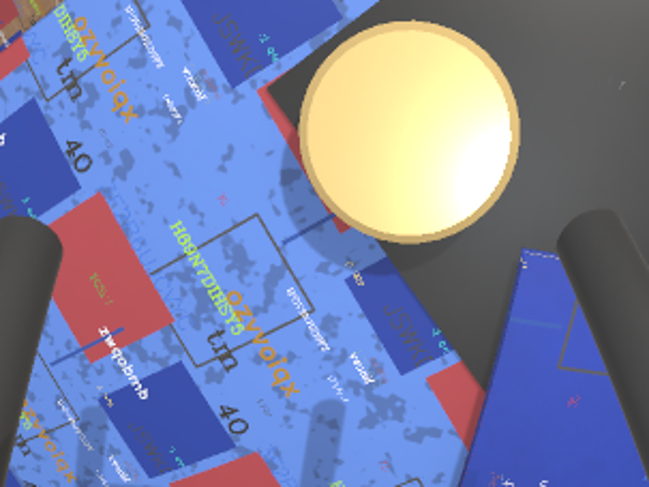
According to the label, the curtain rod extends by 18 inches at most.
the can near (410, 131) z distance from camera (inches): 10
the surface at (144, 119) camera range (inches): 12
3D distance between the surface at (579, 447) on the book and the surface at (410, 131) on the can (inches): 7
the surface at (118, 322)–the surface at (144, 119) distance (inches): 4
